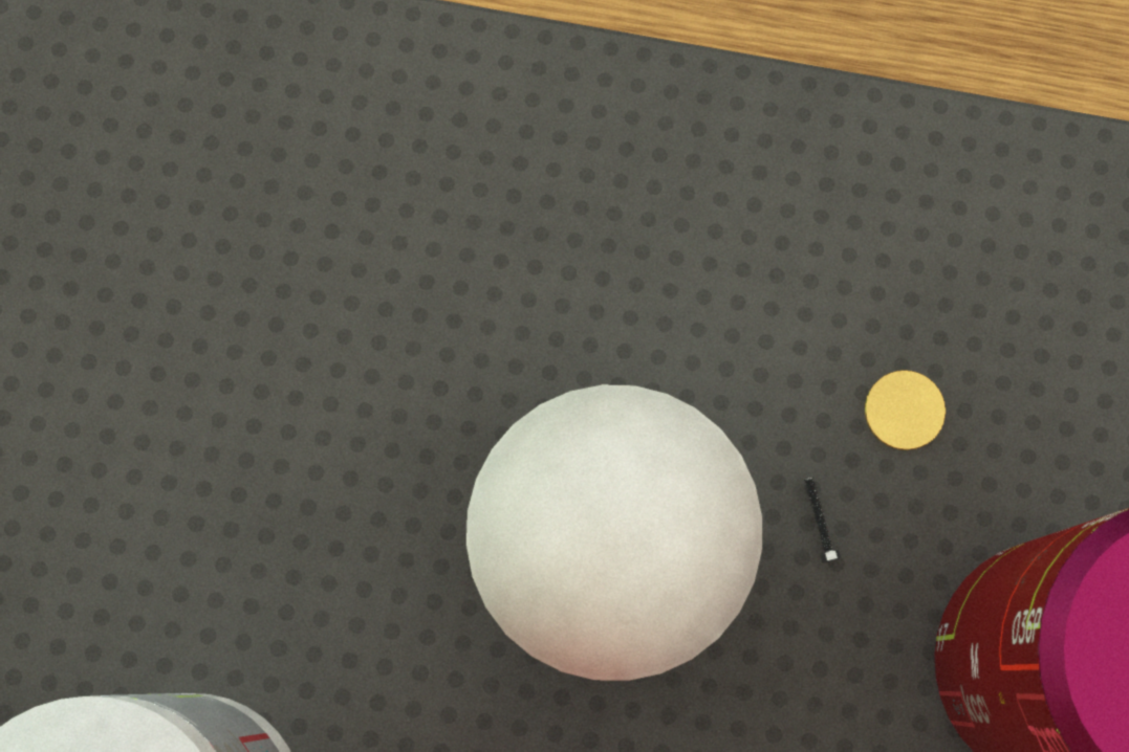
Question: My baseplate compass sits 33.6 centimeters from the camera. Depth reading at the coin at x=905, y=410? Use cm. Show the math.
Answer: Physical span ~ 2.2 cm
Edge pixels: (865, 410), (945, 410)
Span in pixels = 945 - 865 = 80 px
Focal length ~ 1700 px
Depth = focal length * physical span / span in pixels = 1700 * 2.2 / 80 = 46.8 cm
